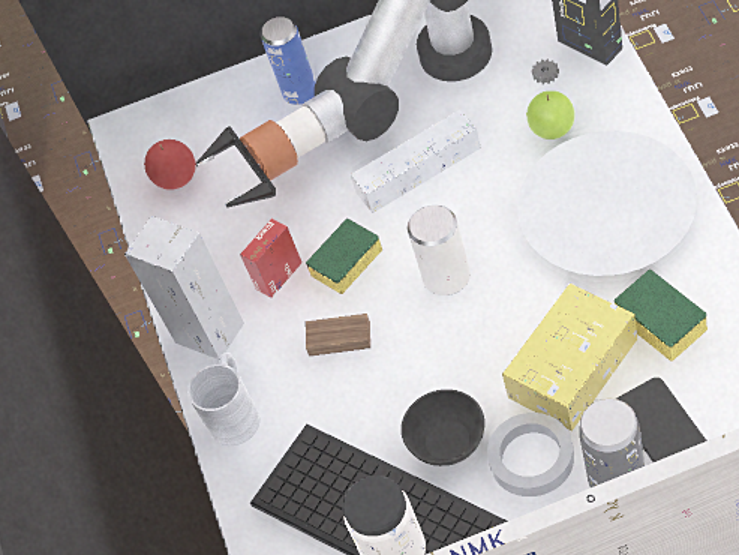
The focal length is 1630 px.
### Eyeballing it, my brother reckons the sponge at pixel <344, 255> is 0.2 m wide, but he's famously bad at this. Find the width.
0.07 m.

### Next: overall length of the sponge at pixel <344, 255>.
0.1 m.

